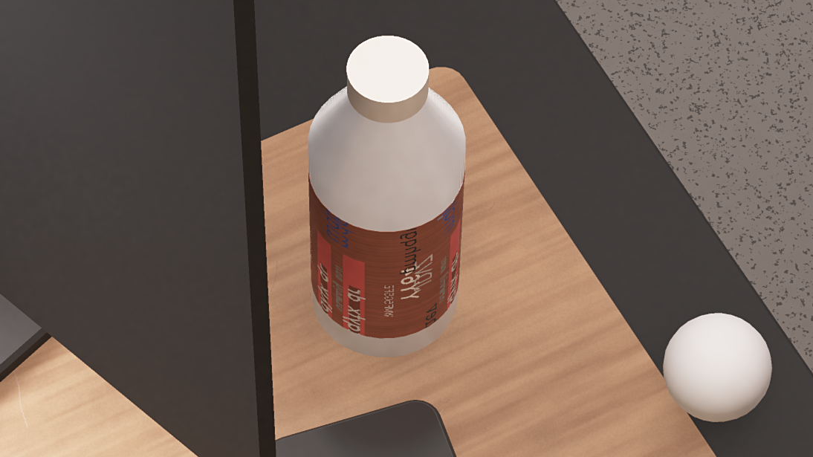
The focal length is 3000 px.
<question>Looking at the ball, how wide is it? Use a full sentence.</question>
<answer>Measured across, the ball comes to 4 cm.</answer>
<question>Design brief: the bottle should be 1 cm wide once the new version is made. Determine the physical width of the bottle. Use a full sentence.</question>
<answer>Edge to edge, the bottle spans 6 cm.</answer>
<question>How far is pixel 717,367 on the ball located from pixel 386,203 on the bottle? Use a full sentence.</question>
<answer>The distance from pixel 717,367 on the ball to pixel 386,203 on the bottle is 15 cm.</answer>
